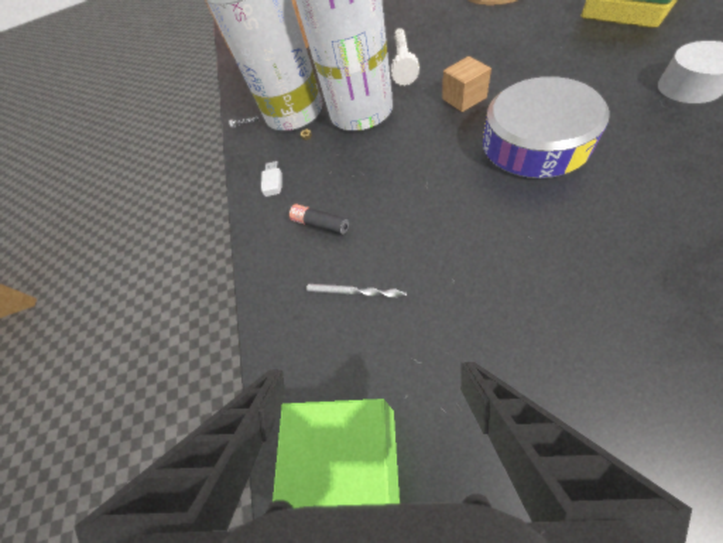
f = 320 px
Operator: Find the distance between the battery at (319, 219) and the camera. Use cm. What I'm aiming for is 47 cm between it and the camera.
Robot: 26.3 cm.
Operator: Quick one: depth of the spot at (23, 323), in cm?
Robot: 134 cm.
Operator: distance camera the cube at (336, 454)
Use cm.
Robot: 14.4 cm.
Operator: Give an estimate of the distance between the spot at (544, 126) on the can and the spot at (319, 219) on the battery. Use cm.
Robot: 18.2 cm.
